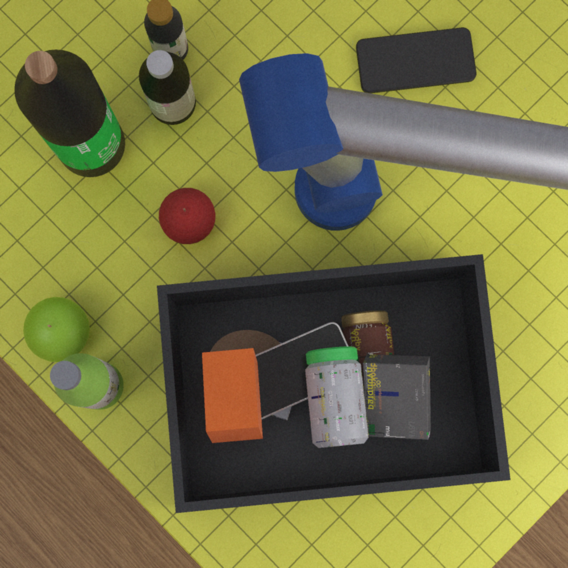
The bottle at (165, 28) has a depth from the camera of 137 centimeters.
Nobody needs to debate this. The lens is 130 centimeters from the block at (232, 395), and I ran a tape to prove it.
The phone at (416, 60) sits 151 centimeters from the camera.
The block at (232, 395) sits 130 centimeters from the camera.
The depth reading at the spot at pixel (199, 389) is 145 centimeters.
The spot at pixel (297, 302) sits 147 centimeters from the camera.
